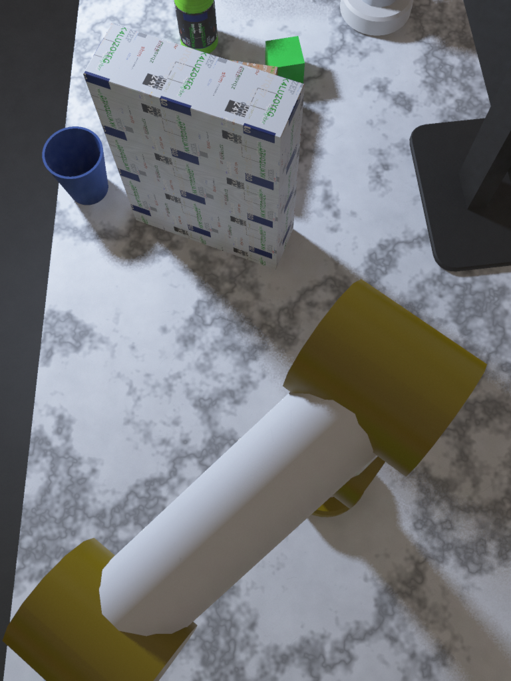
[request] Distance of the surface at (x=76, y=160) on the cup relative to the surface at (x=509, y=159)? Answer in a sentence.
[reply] Measured point to point, the surface at (x=76, y=160) on the cup and the surface at (x=509, y=159) are 54.6 centimeters apart.
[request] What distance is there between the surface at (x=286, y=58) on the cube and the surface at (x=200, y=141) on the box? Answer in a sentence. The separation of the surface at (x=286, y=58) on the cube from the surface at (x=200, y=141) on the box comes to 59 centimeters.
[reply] As the crow flies, the surface at (x=286, y=58) on the cube to the surface at (x=200, y=141) on the box is 59 centimeters.
